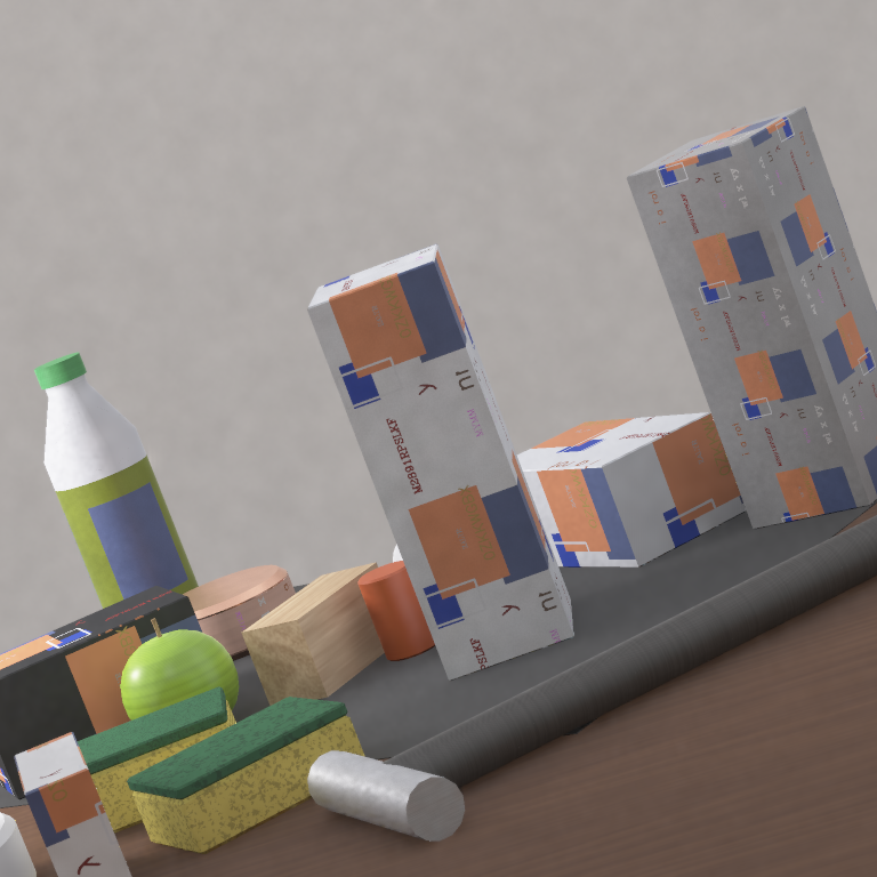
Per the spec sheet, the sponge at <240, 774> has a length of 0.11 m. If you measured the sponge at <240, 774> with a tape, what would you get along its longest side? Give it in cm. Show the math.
Actual span ≈ 11.0 cm (from the question)
Answer: 11.0 cm
